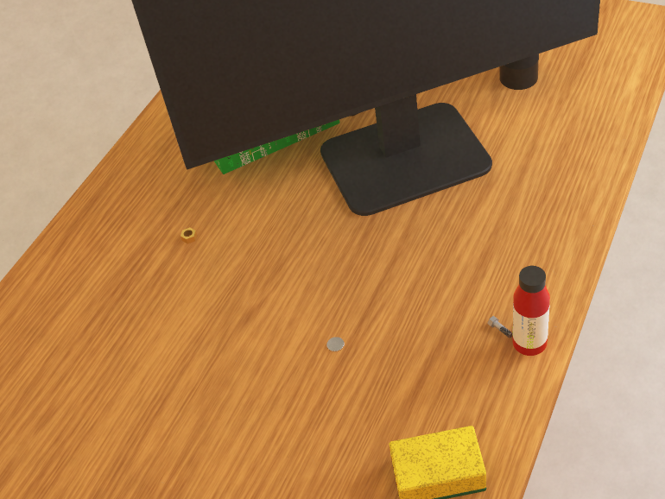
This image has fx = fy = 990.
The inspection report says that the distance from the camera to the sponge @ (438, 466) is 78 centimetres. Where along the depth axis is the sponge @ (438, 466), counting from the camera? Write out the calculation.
Distance from the camera = 78.0 cm (given)
Answer: 78.0 cm
